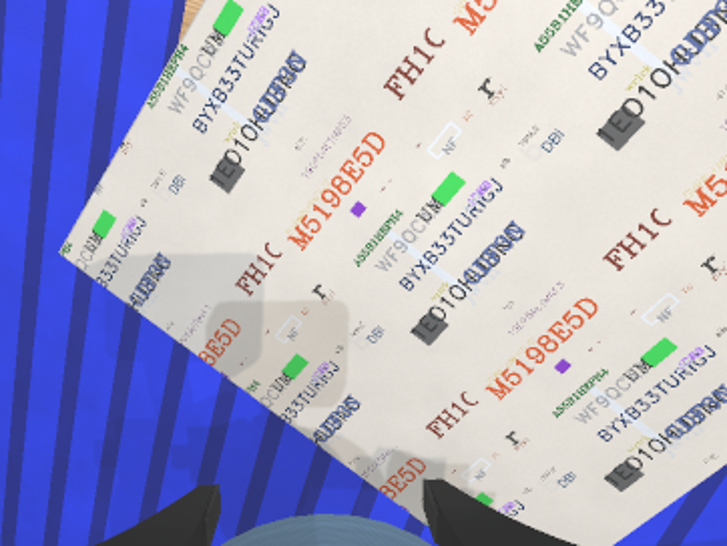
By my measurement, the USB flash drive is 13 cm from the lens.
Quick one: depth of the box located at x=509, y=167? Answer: Approximately 16.6 cm
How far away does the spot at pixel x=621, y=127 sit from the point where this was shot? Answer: Approximately 15.8 cm
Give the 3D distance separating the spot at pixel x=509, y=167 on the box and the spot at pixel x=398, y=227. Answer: Approximately 3.6 cm
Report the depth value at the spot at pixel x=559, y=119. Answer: Approximately 15.9 cm
